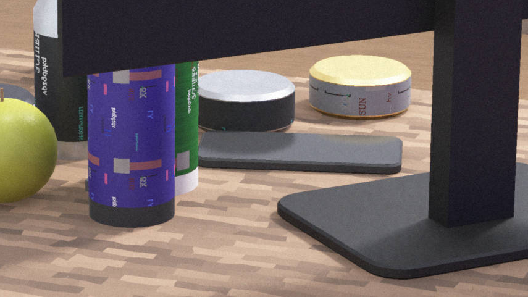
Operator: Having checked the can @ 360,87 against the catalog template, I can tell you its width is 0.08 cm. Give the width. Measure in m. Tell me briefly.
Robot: Roughly 0.08 m. The 0.08 cm figure must have the wrong number or unit.
